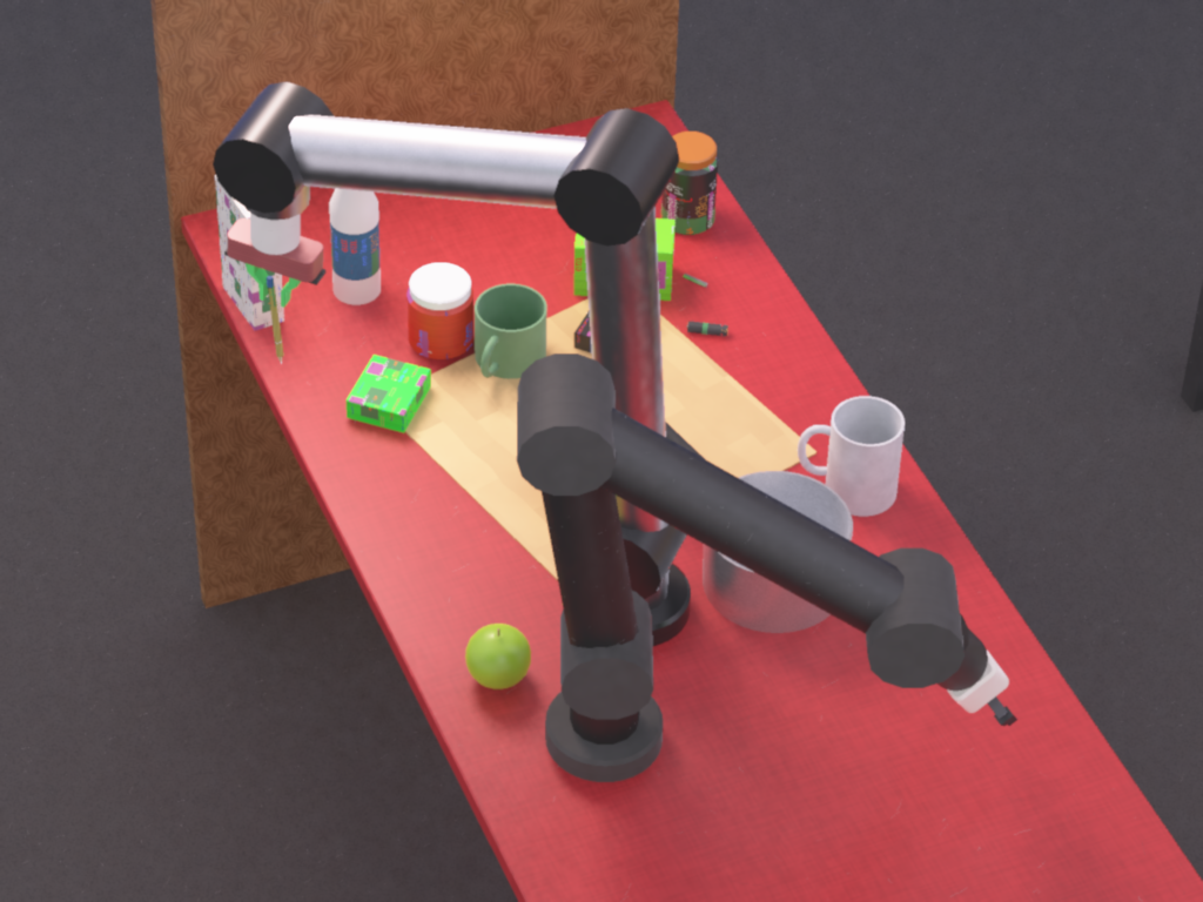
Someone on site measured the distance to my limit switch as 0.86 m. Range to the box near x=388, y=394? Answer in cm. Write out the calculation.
Physical span ≈ 8.2 cm
Edge pixels: (356, 384), (421, 402)
Span in the image = √((421 − 356)² + (402 − 384)²) = 67 px
Focal length ≈ 3450 px
Depth = focal length × physical span / span in the image = 3450 × 8.2 / 67 = 422.2 cm
